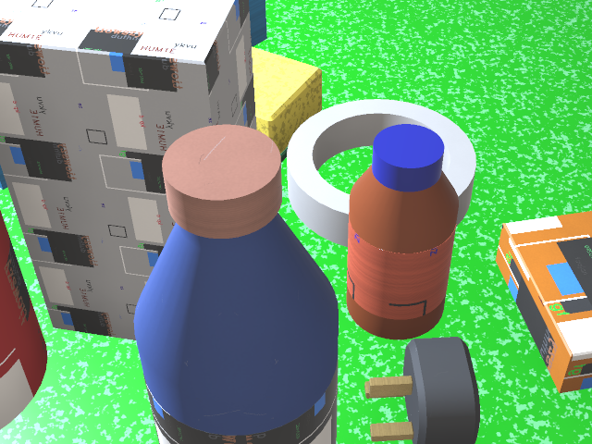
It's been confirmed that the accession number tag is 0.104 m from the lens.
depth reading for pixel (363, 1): 0.657 m
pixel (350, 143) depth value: 0.527 m
